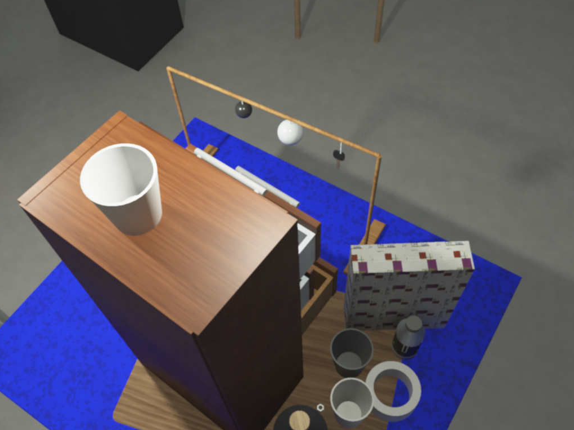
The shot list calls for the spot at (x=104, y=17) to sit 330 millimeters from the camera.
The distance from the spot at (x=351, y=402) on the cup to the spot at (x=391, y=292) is 253 millimeters.
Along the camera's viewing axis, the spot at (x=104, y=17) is 2625 millimeters out.
